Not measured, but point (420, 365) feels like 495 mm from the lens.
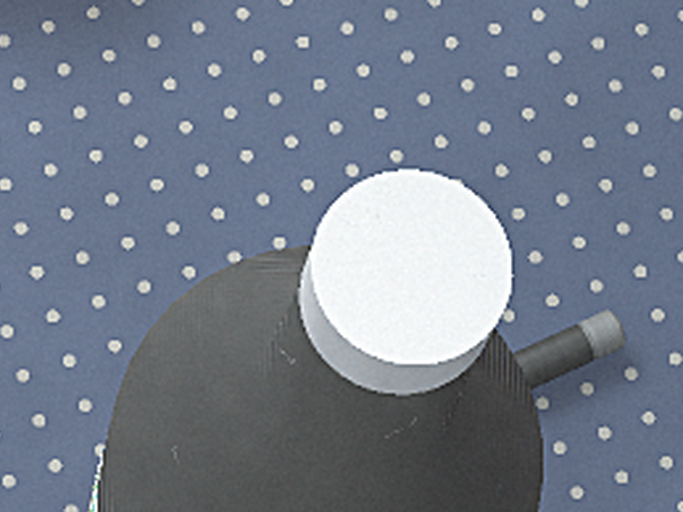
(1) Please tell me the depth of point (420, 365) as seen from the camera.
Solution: 628 mm
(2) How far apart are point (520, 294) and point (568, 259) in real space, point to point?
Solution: 14 mm
